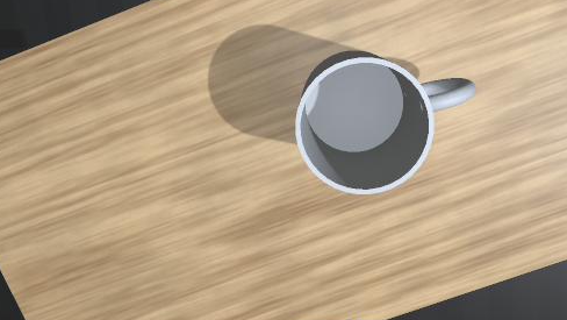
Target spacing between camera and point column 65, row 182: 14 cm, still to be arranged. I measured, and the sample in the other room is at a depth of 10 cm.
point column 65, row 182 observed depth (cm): 47
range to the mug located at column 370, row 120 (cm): 44
